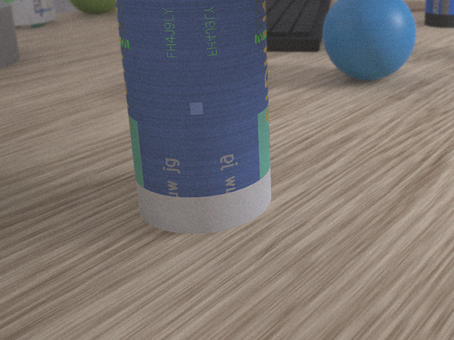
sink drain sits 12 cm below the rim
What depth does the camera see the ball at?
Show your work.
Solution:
Physical size ~ 6.4 cm
Edges: (336, 66), (402, 0)
Apparent size = sqrt((402 - 336)**2 + (66 - 0)**2) = 93 px
Focal length ~ 560 px
Distance from the camera = focal length * physical size / apparent size = 560 * 6.4 / 93 = 38.5 cm
